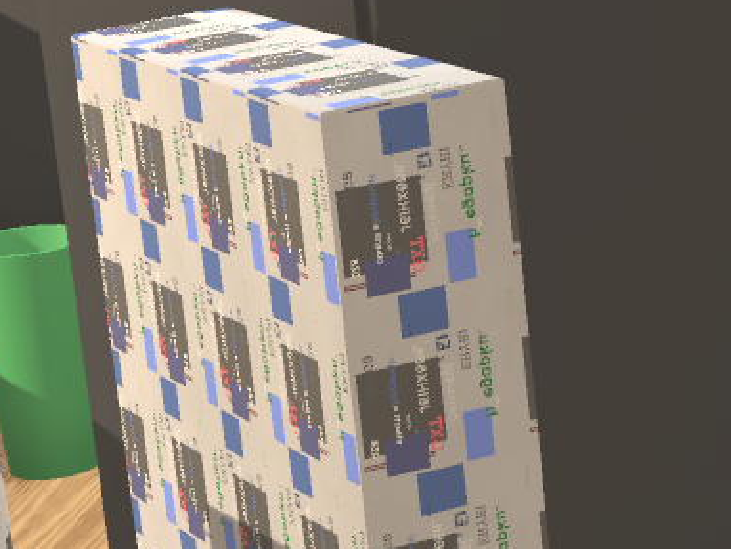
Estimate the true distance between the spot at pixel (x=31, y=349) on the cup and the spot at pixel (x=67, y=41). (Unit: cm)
33.9
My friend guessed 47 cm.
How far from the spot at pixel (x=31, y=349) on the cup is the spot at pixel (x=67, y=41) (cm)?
33.9
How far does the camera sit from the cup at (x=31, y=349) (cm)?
152.8
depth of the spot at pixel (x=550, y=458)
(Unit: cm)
110.2
